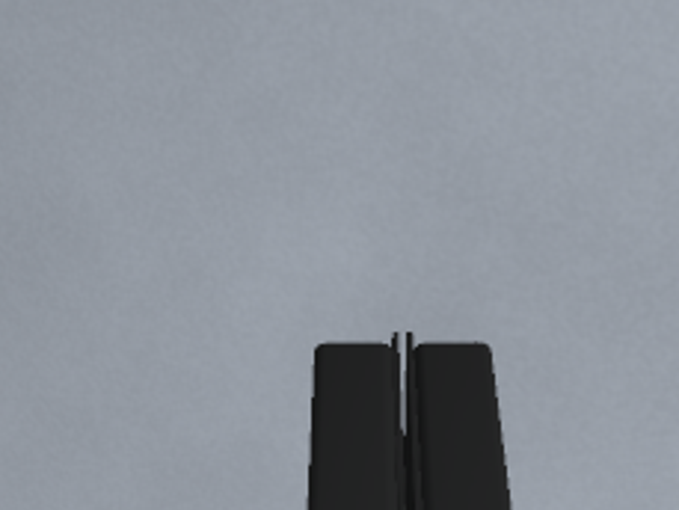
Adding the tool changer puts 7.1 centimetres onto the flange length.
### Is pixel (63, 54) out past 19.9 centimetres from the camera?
No

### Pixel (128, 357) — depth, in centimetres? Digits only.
13.7

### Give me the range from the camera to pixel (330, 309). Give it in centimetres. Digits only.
12.7

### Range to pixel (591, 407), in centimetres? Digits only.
12.2

